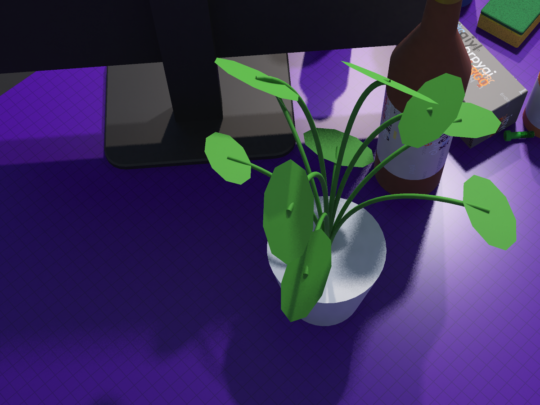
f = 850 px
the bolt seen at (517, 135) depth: 0.961m.
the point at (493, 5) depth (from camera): 1.029m.
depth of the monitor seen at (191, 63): 0.891m.
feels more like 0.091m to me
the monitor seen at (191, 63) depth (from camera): 0.891m.
